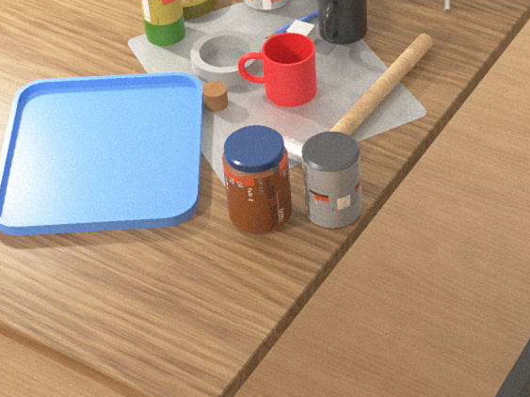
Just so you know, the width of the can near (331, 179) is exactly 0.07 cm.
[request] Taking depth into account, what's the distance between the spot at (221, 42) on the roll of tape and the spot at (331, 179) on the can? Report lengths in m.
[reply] Around 0.43 meters.
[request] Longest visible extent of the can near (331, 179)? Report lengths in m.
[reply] I make the can near (331, 179) about 0.13 meters.
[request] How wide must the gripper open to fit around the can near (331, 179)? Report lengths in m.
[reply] 0.07 cm can't be right. It looks like about 0.07 meters.
